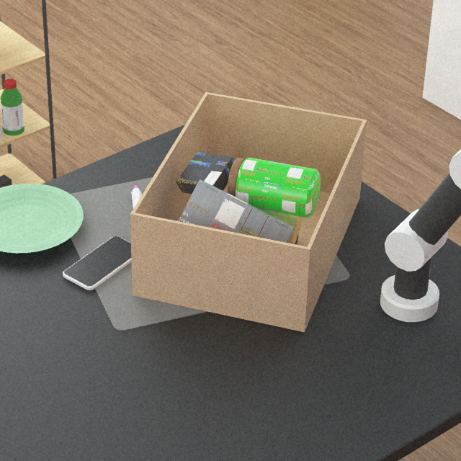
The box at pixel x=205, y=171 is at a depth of 251 centimetres.
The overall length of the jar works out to 15 centimetres.
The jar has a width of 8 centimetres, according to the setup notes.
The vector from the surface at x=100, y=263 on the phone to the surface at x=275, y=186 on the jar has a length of 34 centimetres.
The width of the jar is 8 centimetres.
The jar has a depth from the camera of 242 centimetres.
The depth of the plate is 265 centimetres.
